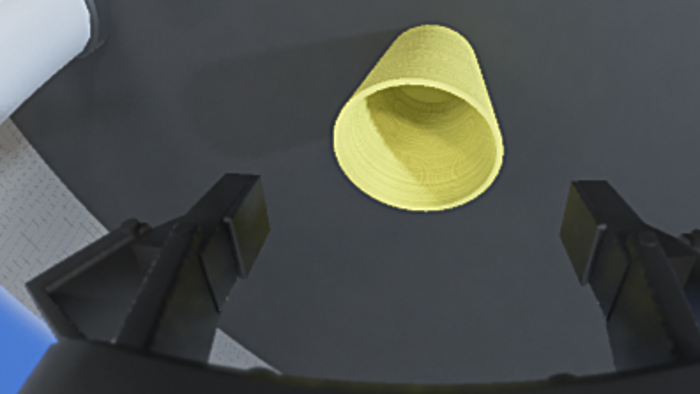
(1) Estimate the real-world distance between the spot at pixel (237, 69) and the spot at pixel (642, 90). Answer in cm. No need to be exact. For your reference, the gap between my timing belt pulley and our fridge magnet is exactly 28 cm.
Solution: 29 cm.
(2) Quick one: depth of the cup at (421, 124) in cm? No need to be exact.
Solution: 27 cm.
